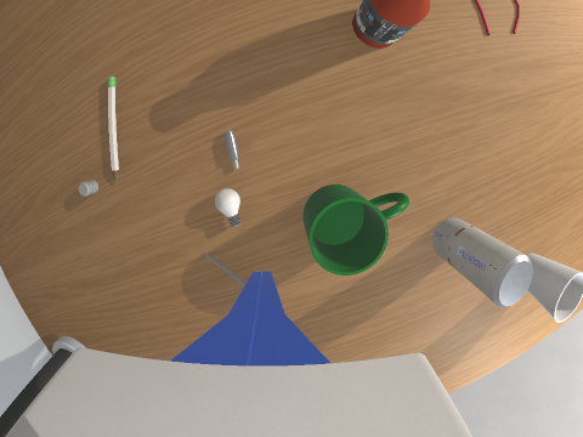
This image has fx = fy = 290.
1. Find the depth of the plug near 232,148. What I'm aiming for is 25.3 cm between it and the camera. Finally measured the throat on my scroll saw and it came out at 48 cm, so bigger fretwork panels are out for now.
28.6 cm
